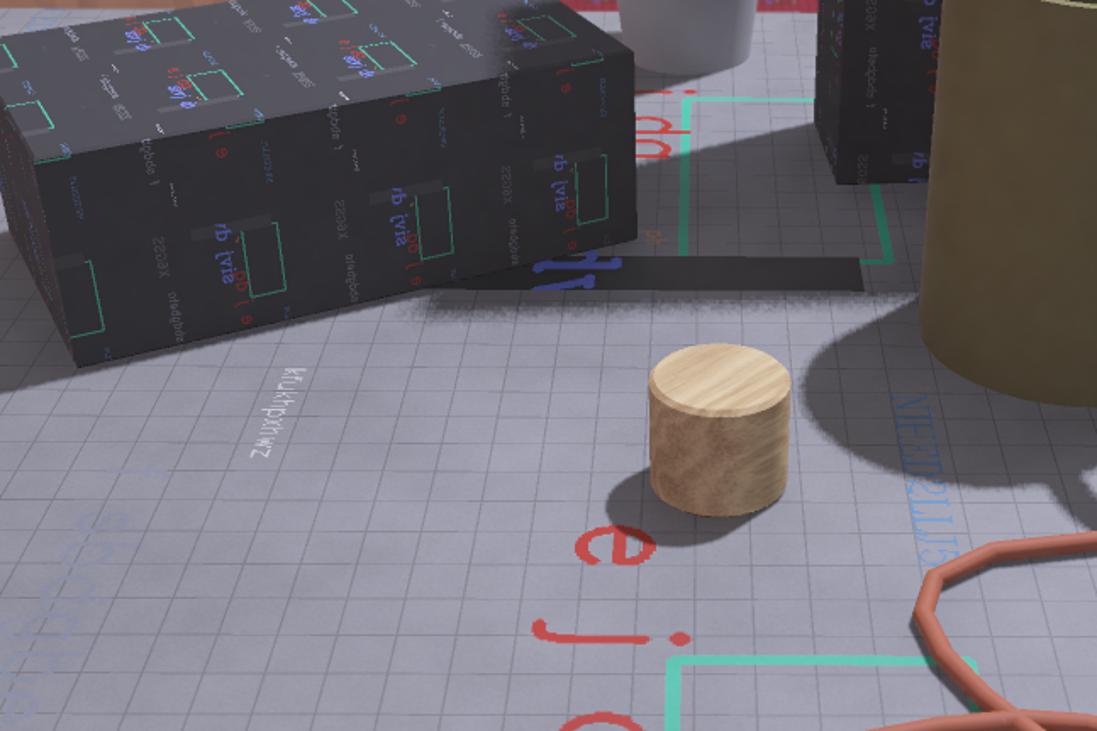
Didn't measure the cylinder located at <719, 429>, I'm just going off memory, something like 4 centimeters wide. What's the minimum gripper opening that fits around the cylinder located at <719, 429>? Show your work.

Depth ~ 41.7 cm
Opposite edges: (650, 430), (789, 430)
Span in pixels = 789 - 650 = 139 px
Focal length ~ 1770 px
Real span = depth * span in pixels / focal length = 41.7 * 139 / 1770 = 3.3 cm
